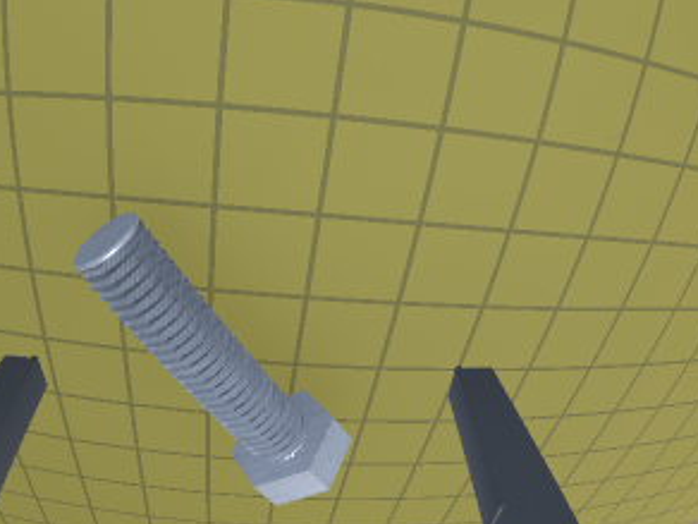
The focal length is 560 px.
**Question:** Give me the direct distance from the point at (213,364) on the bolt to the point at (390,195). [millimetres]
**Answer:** 49mm

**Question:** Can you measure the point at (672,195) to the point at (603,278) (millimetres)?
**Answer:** 27mm

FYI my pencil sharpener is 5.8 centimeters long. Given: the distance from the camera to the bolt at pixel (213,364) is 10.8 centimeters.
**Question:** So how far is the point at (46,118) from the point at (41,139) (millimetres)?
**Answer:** It comes to 5mm.

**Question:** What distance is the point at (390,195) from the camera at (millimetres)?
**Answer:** The camera is 110mm from the point at (390,195).

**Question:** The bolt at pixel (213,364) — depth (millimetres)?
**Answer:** It's 108mm away.

